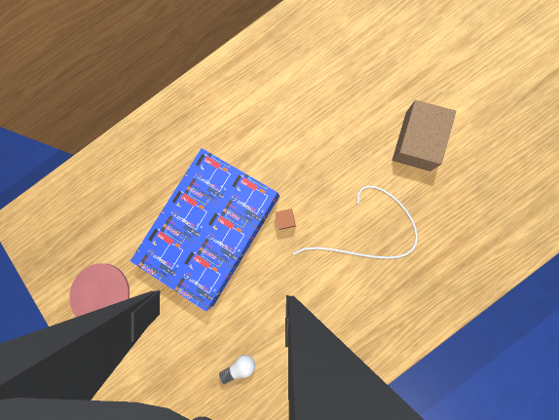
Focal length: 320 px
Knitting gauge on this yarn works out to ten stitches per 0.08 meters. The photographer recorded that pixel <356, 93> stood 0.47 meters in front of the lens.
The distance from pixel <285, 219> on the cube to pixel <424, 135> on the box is 0.215 meters.
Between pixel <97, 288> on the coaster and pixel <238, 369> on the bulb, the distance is 0.237 meters.
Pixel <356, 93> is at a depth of 0.47 meters.
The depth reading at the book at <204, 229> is 0.432 meters.
